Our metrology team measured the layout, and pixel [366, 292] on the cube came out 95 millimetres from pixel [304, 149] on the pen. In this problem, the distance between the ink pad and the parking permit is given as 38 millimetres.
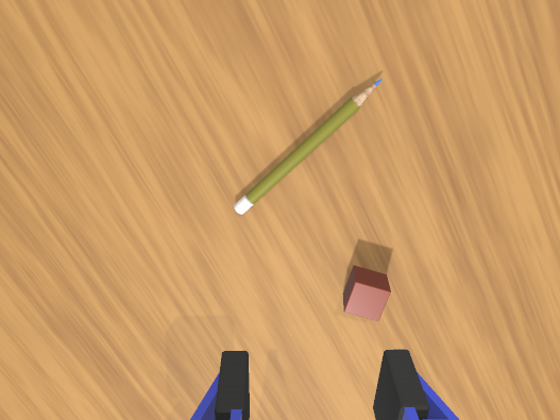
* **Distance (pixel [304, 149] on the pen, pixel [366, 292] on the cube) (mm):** 95
